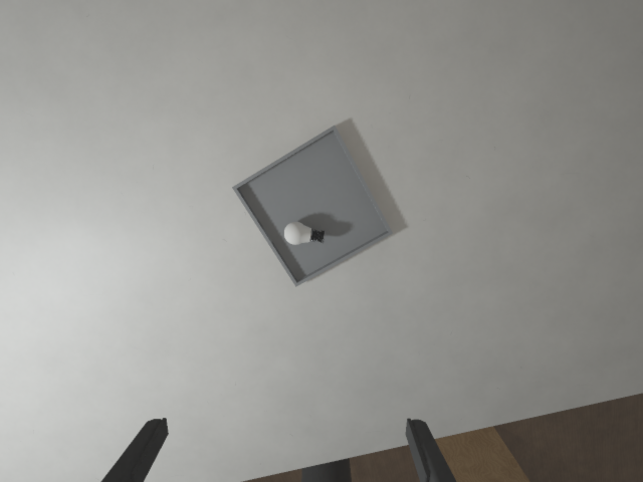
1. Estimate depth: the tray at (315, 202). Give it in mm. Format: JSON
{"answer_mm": 399}
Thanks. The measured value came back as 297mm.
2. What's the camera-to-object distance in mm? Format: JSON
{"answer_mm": 297}
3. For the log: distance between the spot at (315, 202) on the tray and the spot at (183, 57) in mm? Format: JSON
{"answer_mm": 162}
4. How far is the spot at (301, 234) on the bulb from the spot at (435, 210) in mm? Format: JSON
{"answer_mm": 127}
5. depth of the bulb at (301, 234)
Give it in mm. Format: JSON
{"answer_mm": 285}
